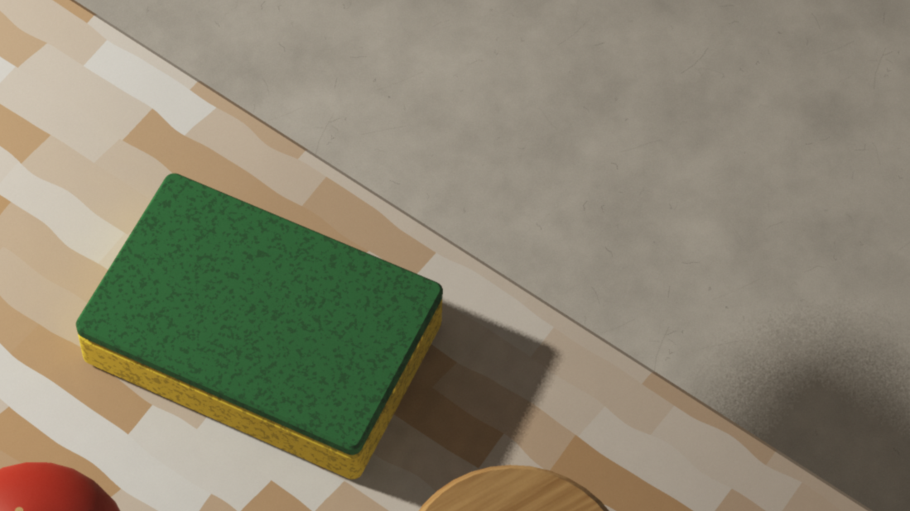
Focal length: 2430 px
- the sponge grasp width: 7 cm
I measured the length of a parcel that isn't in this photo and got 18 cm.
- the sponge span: 11 cm
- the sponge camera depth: 82 cm
